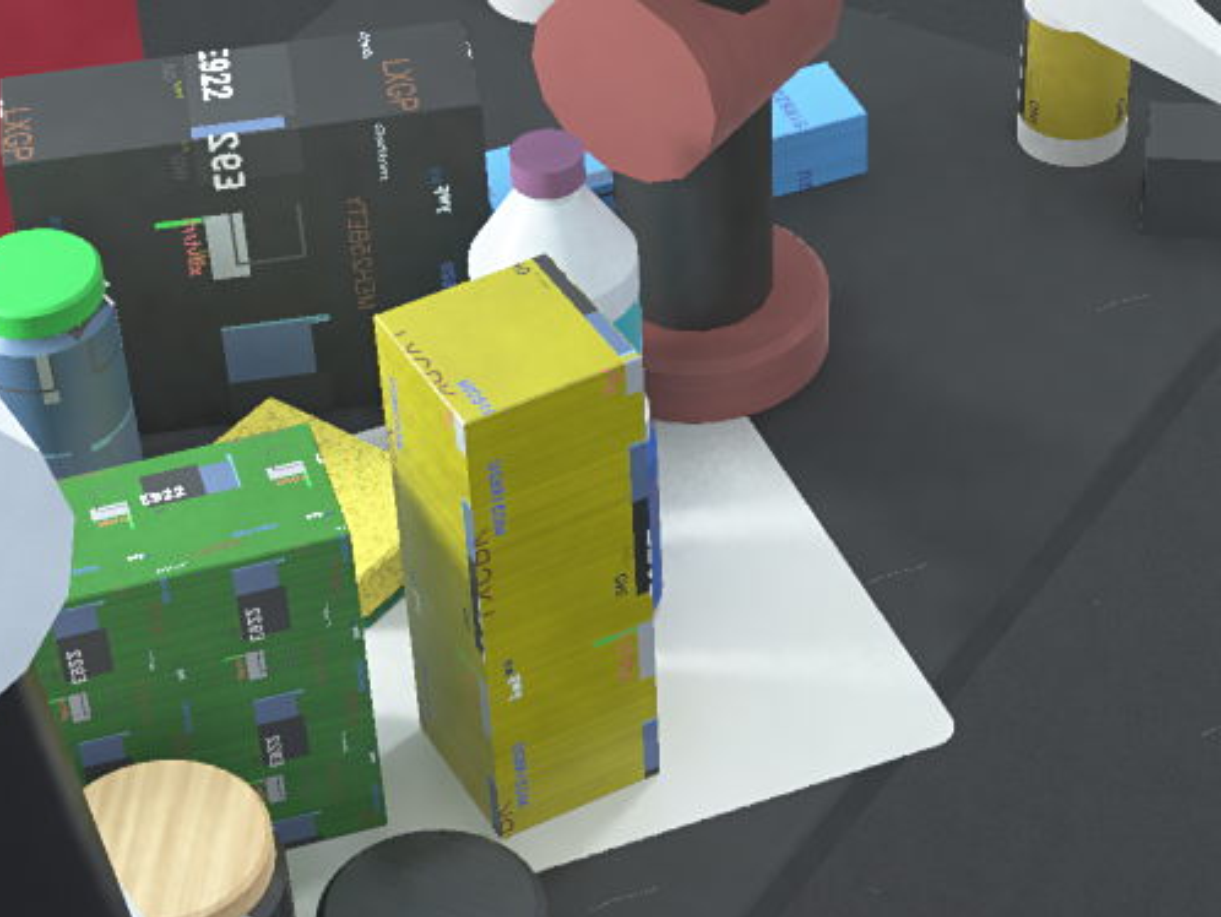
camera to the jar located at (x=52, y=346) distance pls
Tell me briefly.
About 132 cm from the camera.
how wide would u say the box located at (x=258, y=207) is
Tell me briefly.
Somewhere near 17 cm.
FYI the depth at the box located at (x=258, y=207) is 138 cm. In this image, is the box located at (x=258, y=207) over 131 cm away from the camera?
Yes
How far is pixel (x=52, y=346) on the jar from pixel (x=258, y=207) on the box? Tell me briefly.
12 cm
